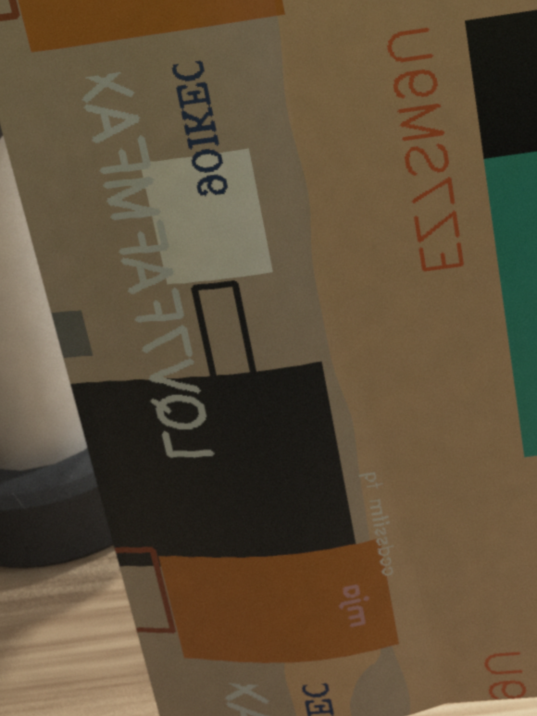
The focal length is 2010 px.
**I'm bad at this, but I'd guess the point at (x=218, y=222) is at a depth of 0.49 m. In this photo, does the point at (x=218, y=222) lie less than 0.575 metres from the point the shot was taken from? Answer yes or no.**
Yes

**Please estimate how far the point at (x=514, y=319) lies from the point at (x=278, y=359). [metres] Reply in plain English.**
It's about 0.057 metres.

